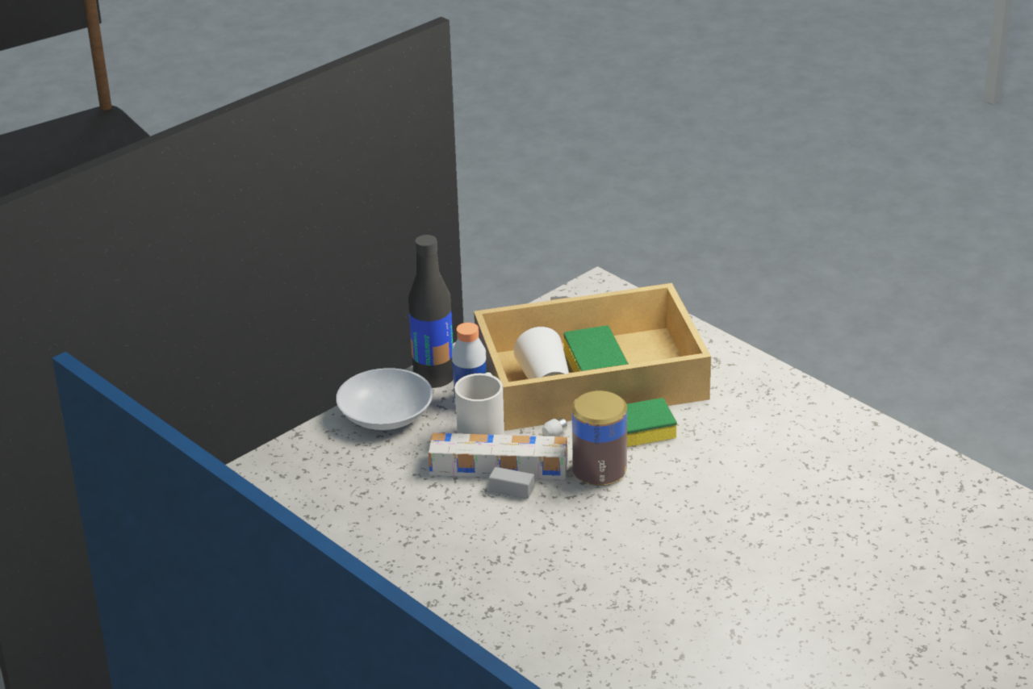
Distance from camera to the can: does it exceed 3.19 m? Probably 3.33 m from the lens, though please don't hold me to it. No
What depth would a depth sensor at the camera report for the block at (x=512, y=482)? 2.75 m
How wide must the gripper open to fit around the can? 0.07 m
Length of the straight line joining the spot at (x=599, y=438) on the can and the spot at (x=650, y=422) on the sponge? 0.14 m
